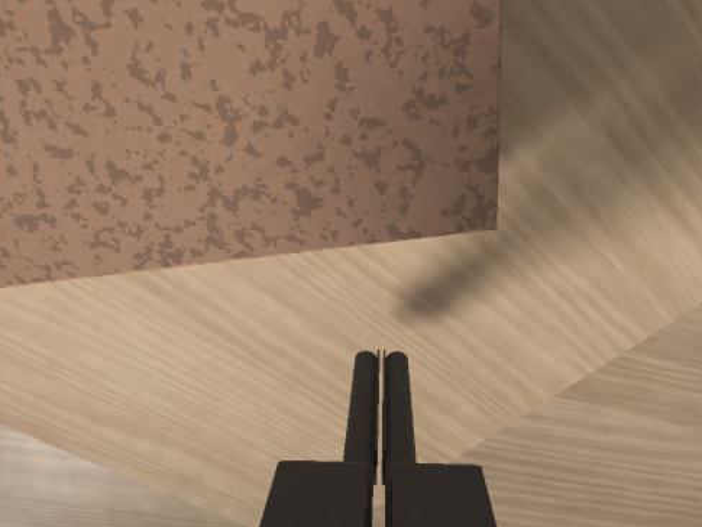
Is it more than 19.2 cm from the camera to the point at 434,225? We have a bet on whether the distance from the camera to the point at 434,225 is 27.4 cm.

No.

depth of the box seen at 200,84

5.6 cm.

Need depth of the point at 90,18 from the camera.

5.3 cm.

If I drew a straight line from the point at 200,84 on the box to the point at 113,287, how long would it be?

8.1 cm.

